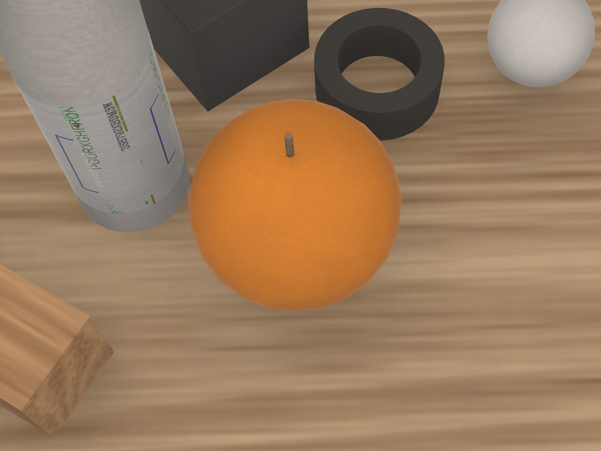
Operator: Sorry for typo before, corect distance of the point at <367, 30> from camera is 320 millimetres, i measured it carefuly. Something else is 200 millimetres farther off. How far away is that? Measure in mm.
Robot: Going by the figure you gave, it's 520 millimetres.
